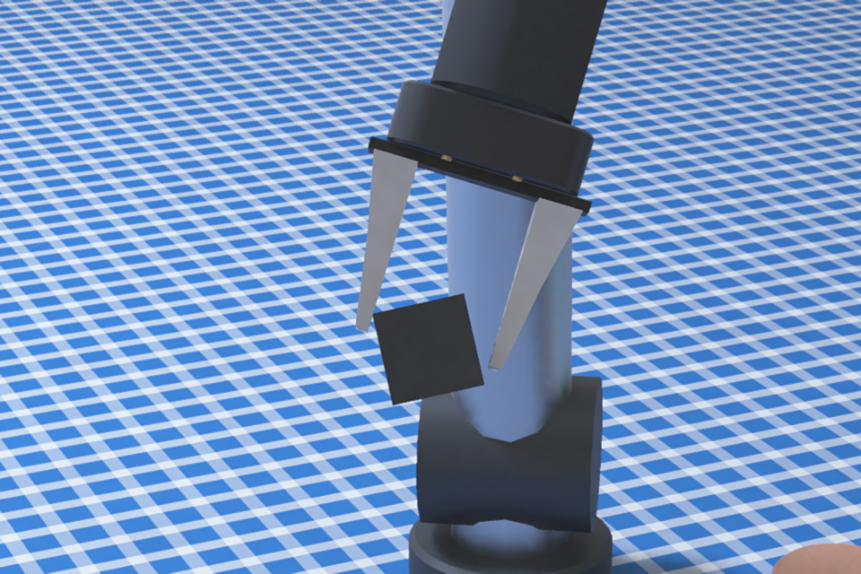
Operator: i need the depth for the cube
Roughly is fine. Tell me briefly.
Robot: Close to 117 cm.
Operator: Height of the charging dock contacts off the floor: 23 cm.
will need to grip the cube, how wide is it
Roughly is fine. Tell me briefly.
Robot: Close to 4 cm.
